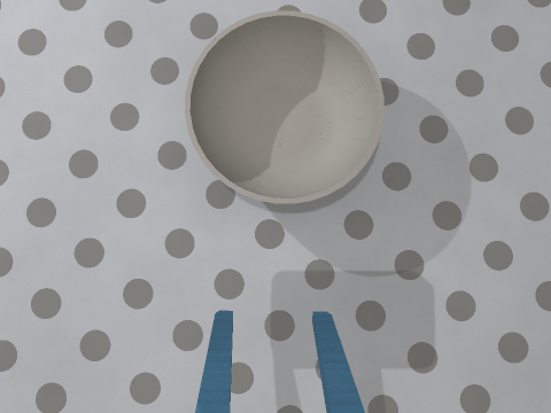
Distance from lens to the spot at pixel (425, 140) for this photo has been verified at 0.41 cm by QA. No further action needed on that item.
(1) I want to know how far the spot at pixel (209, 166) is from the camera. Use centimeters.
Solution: 25 cm.
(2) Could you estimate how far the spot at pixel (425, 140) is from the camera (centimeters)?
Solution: Roughly 29.4 cm. The 0.41 cm figure must have the wrong number or unit.
